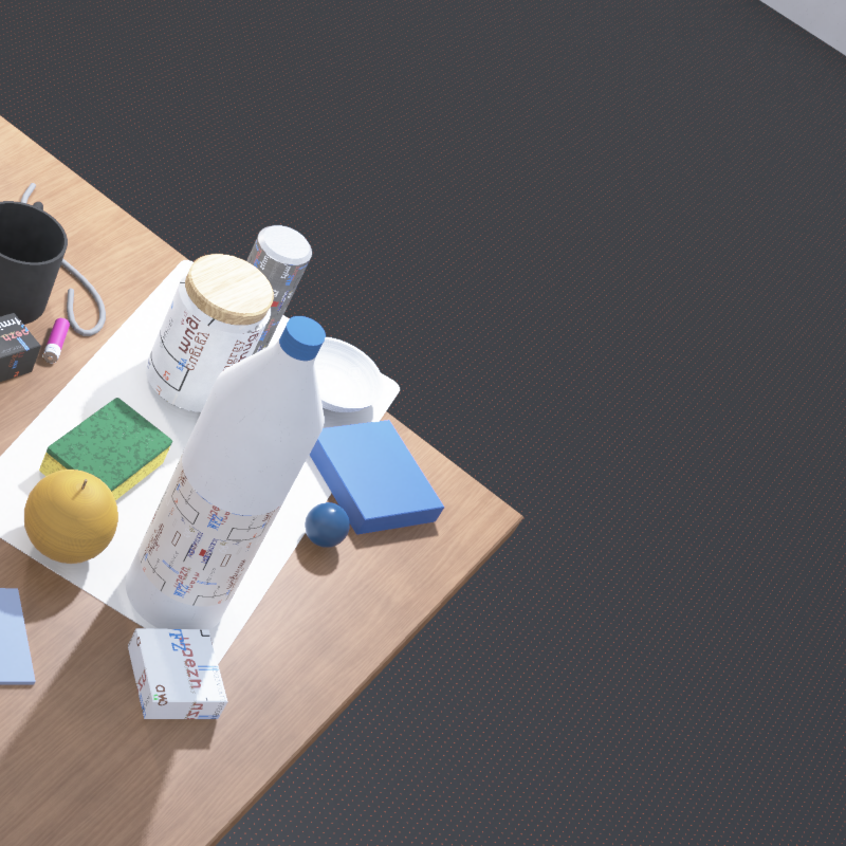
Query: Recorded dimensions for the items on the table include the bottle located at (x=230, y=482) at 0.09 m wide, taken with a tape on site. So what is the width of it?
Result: 0.09 m
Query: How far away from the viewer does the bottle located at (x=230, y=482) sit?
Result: Around 1.4 m
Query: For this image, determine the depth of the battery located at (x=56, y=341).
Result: Around 1.72 m
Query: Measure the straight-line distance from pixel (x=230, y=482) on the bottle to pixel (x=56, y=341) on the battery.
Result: Around 0.38 m
